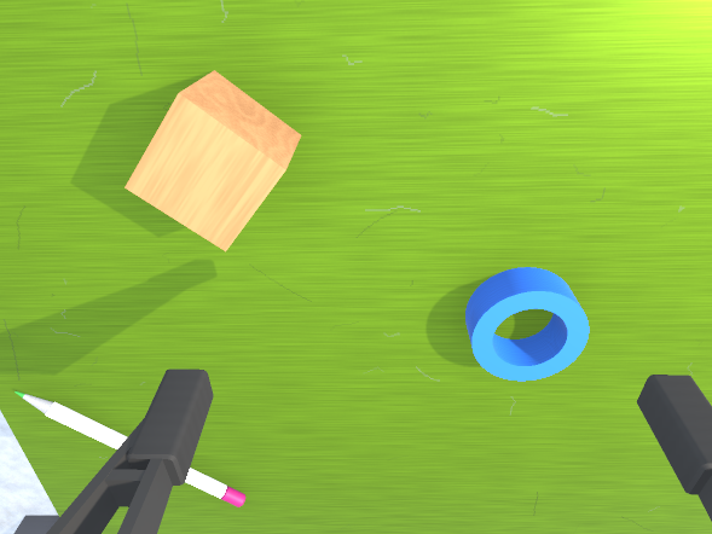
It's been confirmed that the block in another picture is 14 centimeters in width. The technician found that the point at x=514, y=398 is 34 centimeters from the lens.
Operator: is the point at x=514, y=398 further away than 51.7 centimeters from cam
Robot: No
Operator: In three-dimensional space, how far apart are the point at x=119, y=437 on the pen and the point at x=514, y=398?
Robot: 28.4 centimeters
